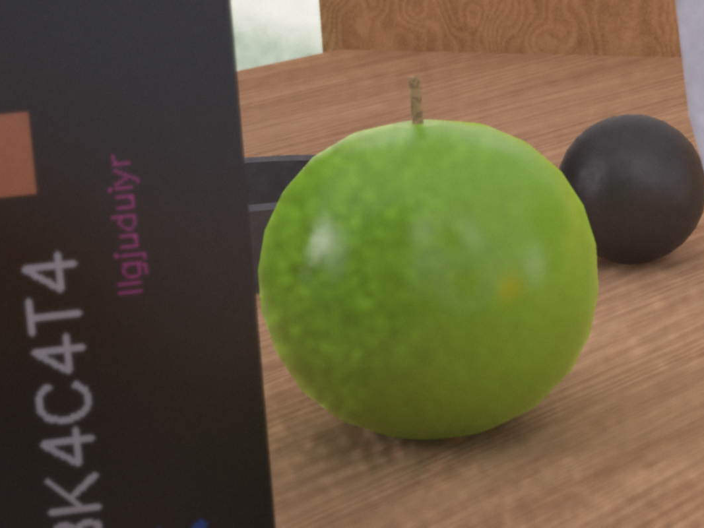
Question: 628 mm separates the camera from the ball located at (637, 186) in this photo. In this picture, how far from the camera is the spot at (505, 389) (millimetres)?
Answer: 472 mm

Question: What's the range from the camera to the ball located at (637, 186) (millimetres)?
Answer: 628 mm

